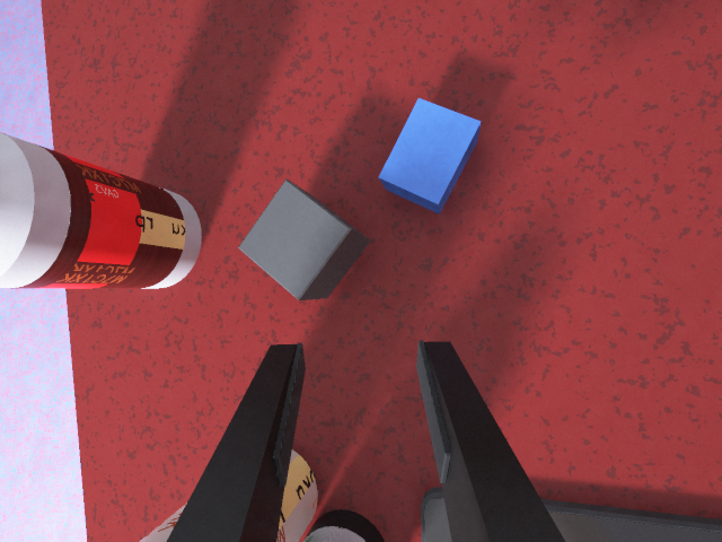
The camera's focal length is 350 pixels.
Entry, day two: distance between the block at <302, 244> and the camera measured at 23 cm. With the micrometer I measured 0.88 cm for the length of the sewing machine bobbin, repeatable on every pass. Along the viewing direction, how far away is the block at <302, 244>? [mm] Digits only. 230
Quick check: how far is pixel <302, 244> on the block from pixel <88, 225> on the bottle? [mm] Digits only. 132
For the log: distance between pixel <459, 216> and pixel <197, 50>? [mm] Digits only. 288
